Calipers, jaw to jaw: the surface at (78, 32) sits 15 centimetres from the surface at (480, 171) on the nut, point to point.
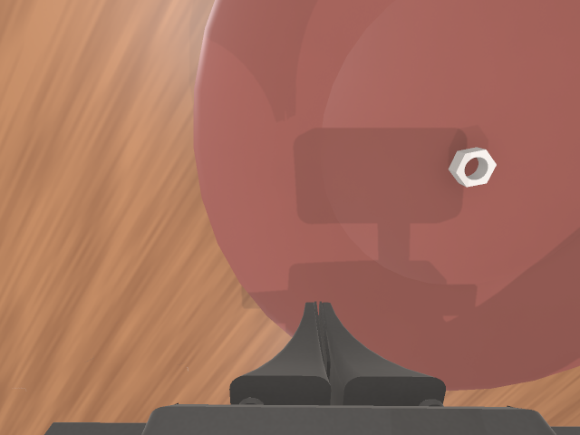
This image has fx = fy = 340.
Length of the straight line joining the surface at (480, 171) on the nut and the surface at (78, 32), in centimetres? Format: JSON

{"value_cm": 15}

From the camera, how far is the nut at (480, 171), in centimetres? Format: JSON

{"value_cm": 12.6}

